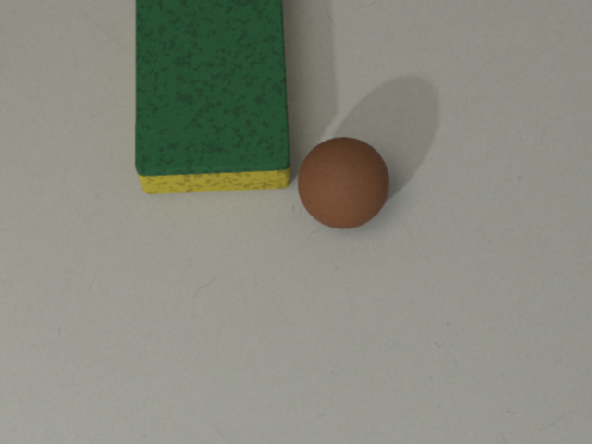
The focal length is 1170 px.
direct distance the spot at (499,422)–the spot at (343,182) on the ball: 4.7 inches
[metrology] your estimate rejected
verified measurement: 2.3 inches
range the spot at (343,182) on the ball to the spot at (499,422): 2.3 inches
